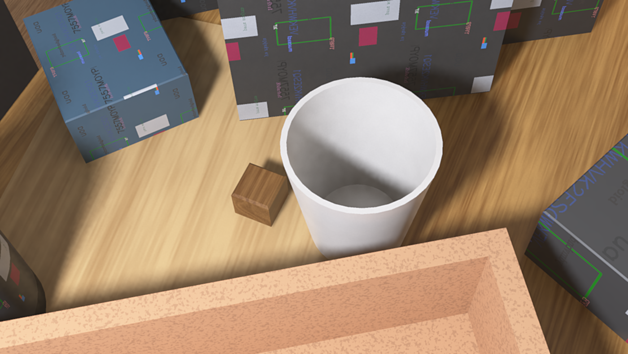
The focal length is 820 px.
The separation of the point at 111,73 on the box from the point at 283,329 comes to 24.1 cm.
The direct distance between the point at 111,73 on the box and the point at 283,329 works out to 24.1 cm.
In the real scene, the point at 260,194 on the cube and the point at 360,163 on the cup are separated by 7.9 cm, point to point.
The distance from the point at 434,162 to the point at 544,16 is 24.3 cm.
